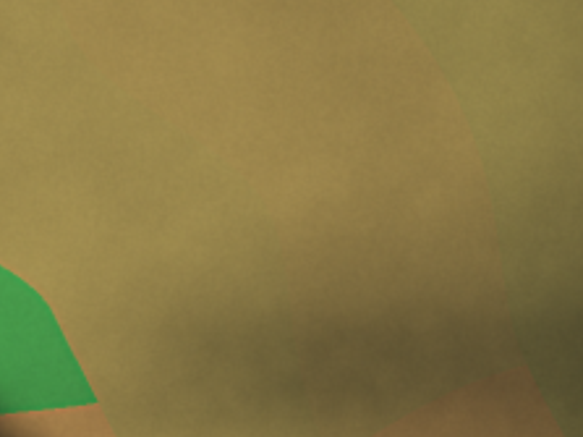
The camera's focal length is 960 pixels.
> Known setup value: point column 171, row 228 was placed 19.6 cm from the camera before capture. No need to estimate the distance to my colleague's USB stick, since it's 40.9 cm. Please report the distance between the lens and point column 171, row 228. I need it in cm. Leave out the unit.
19.6
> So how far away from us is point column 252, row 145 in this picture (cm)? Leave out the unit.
19.6
